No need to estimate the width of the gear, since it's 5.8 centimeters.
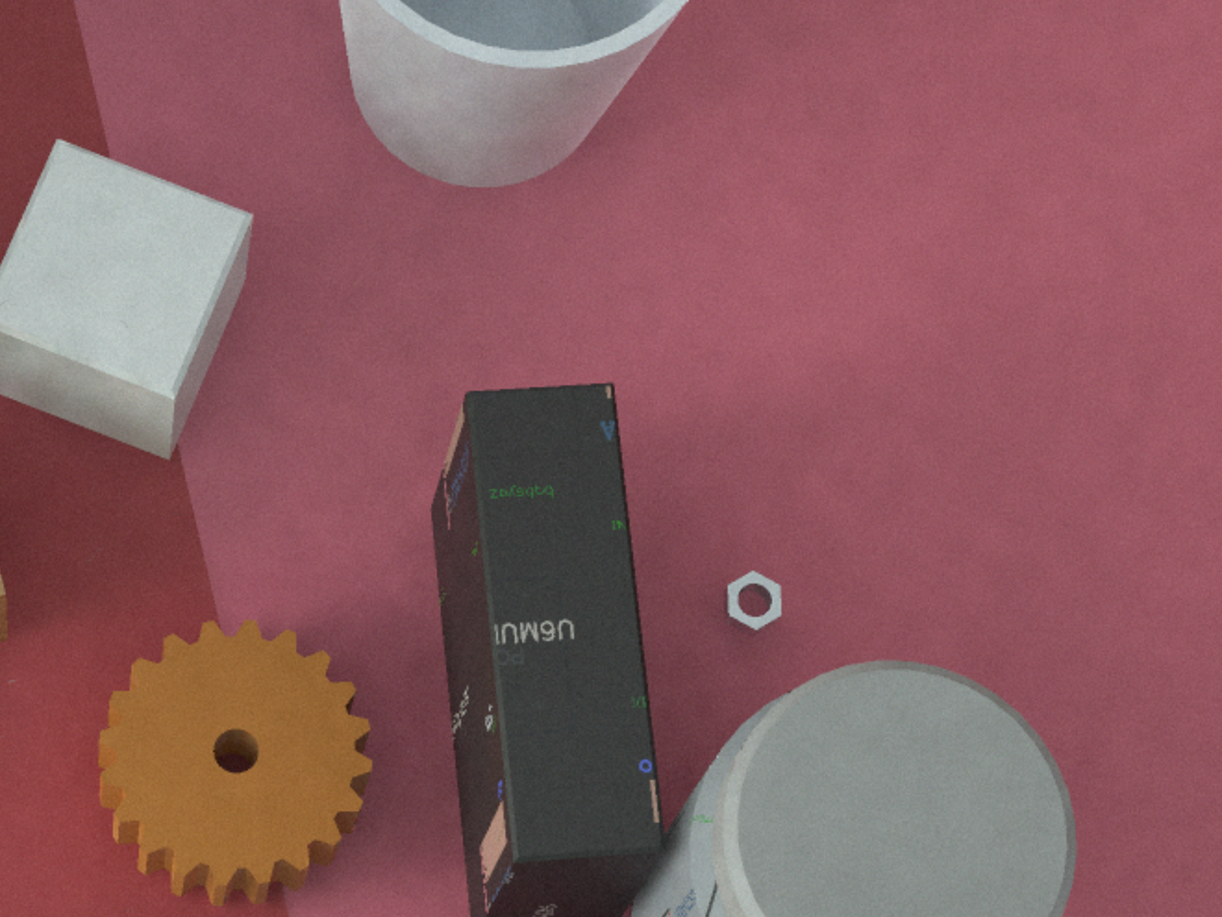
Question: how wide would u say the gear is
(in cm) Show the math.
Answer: Physical size ≈ 5.8 cm (from the question)
So the width is 5.8 cm.
